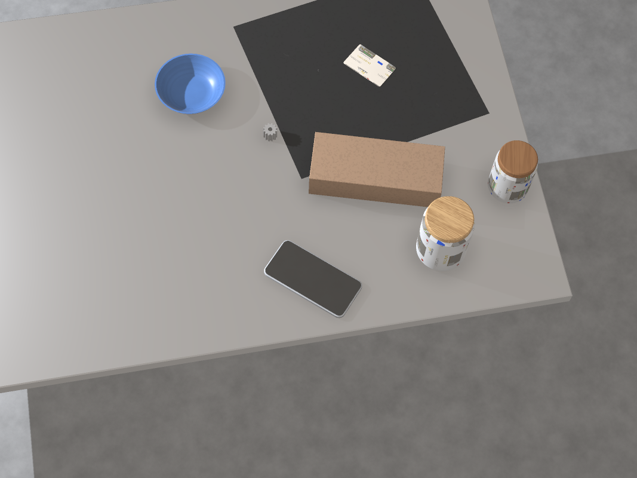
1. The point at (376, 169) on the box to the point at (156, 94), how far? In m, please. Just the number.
0.43
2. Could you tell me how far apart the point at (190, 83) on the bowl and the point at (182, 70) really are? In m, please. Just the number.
0.03
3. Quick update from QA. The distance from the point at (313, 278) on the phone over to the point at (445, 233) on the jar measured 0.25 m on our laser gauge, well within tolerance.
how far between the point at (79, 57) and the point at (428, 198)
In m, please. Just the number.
0.71
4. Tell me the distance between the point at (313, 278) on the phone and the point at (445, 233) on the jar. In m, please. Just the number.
0.25
